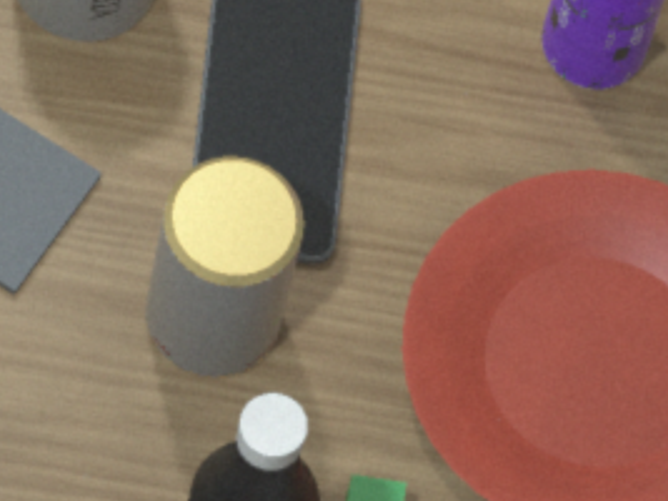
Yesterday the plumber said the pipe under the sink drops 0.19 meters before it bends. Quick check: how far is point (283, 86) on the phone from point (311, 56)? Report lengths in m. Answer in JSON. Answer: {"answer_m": 0.02}
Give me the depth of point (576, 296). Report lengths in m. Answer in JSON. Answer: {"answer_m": 3.41}
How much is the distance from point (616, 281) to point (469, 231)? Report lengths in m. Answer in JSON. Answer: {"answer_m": 0.08}
